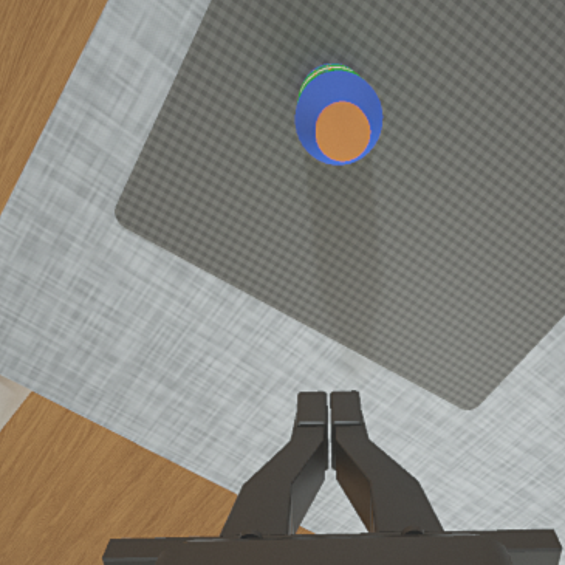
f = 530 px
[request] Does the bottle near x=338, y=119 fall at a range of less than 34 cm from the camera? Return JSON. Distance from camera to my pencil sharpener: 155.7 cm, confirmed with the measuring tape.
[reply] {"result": true}
